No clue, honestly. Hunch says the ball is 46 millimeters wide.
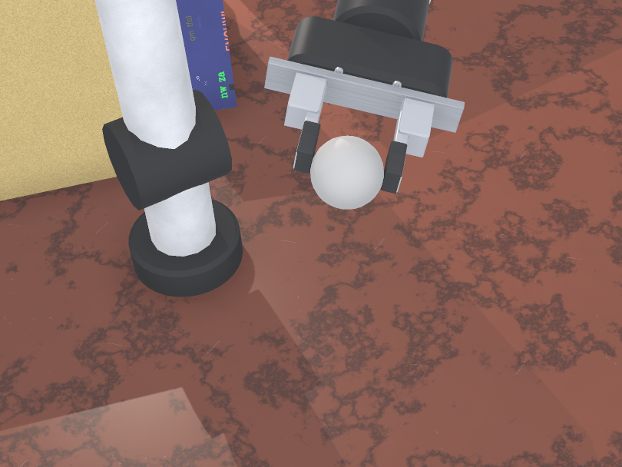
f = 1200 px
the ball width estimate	39 millimeters
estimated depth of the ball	628 millimeters
